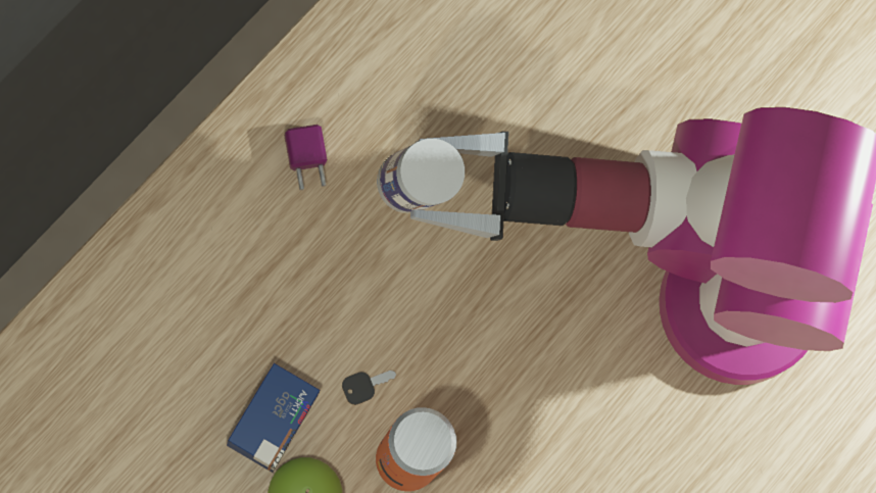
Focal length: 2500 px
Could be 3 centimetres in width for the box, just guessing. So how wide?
4 centimetres
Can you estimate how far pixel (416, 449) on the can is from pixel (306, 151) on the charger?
30 centimetres
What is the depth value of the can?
194 centimetres
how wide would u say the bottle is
5 centimetres
